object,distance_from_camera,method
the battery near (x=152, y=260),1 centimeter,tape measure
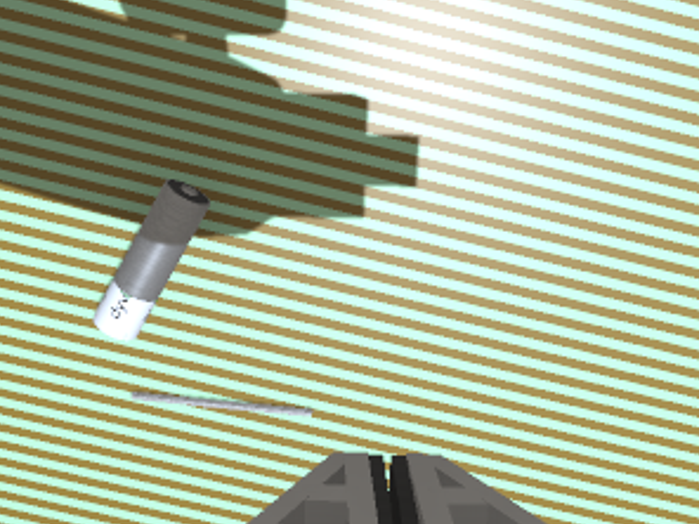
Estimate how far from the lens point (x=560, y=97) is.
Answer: Around 30.6 centimeters.
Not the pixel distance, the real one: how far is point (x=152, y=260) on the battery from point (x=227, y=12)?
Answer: I'd say 10.6 centimeters.
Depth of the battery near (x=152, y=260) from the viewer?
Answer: I think there's been a mix-up: it looks like 30.4 centimeters, not 1 centimeter.
